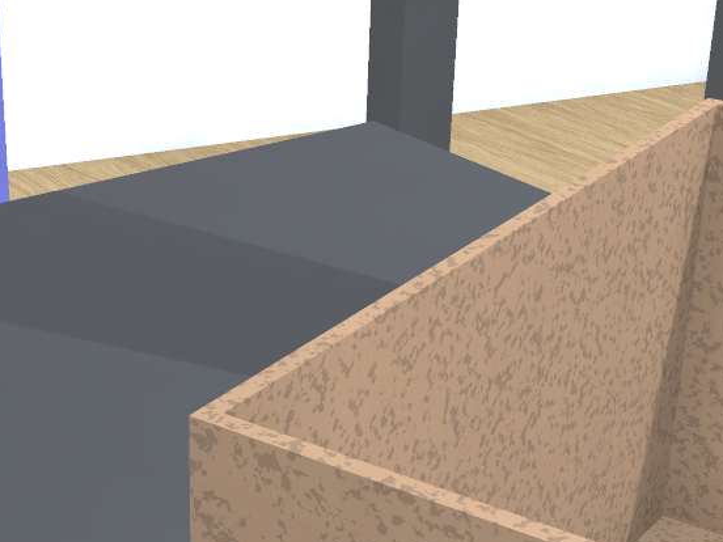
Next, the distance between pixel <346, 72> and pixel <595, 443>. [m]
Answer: 2.69
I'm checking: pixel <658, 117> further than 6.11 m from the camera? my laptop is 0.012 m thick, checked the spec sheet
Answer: no
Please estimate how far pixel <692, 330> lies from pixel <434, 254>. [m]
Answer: 0.3
